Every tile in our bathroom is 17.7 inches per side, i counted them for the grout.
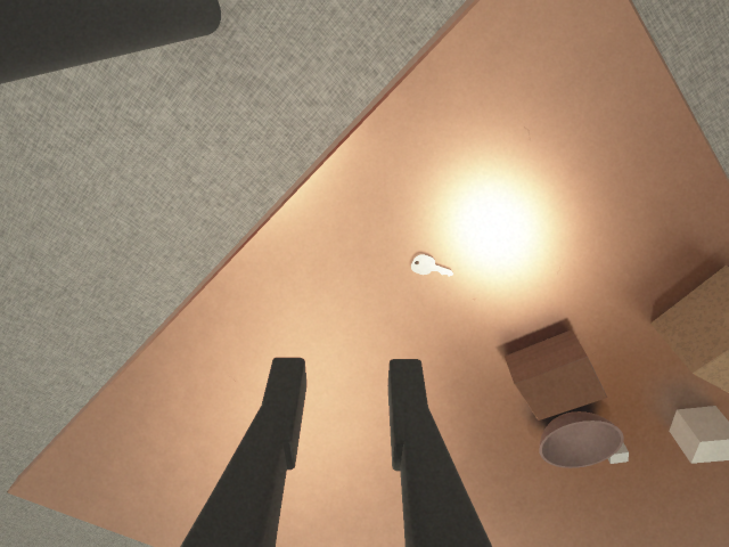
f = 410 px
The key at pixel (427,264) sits 14.1 inches from the camera.
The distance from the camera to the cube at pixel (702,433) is 17.3 inches.
